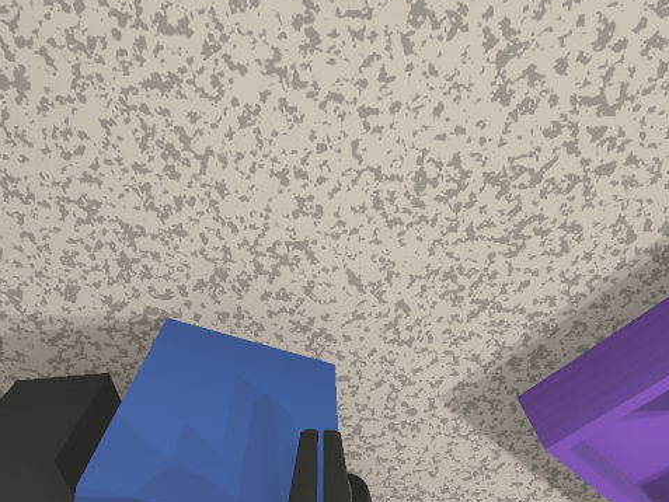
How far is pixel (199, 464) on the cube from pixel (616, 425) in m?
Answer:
Approximately 0.161m.
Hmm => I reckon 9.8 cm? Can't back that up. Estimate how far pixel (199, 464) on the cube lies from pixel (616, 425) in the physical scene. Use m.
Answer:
Approximately 0.161m.
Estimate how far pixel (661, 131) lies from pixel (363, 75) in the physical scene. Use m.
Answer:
Approximately 0.087m.
